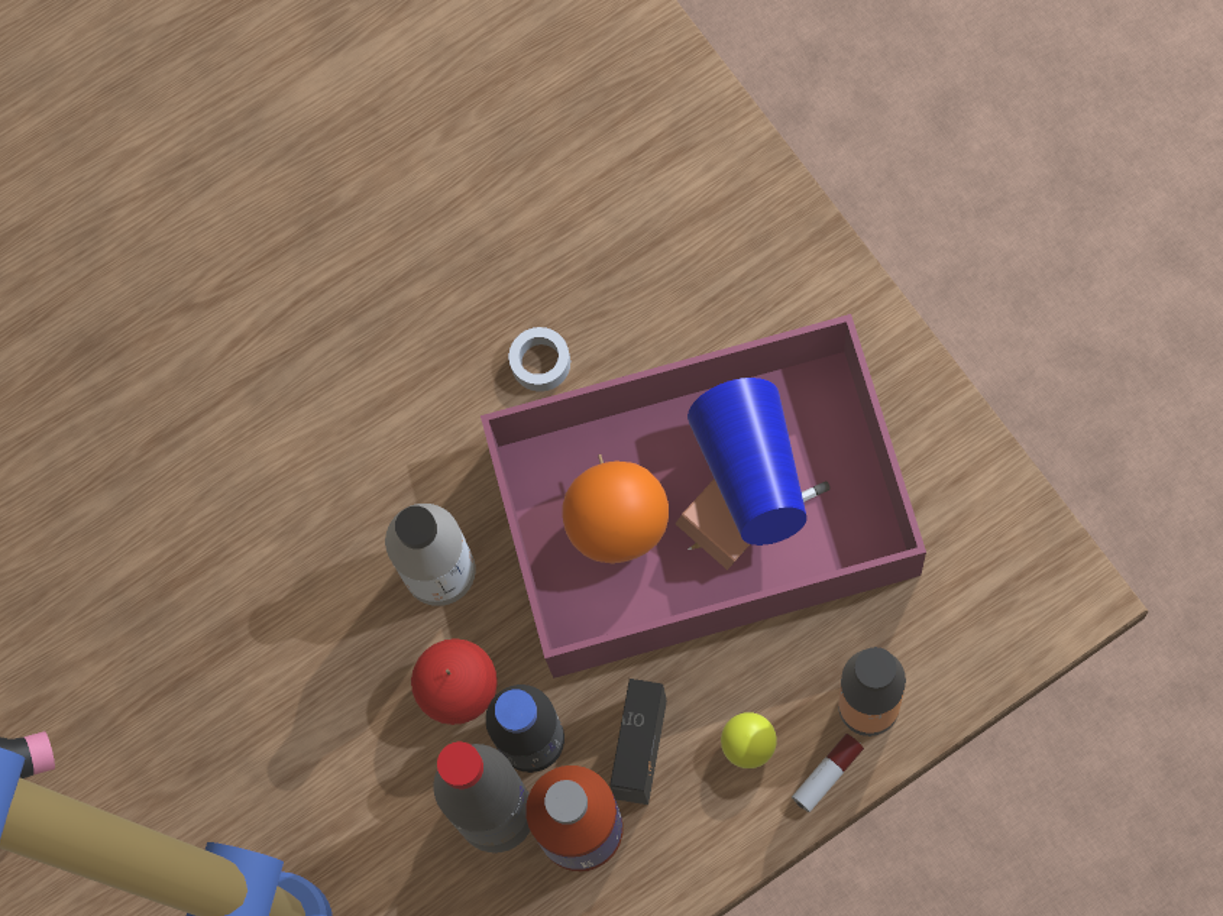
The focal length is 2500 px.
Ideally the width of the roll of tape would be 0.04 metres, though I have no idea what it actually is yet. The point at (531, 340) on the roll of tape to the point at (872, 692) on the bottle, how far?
0.43 metres.

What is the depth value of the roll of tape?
2.03 metres.

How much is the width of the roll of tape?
0.05 metres.

